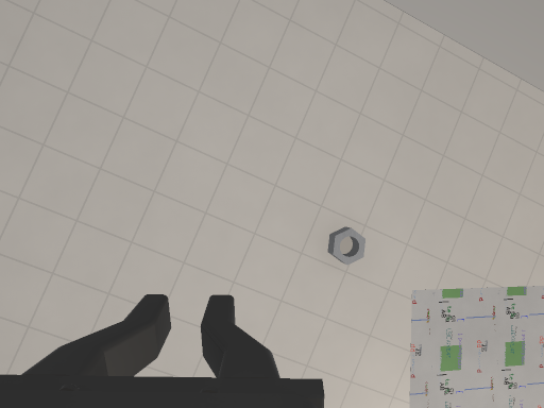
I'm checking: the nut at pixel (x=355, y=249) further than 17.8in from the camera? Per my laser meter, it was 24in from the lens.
Yes.
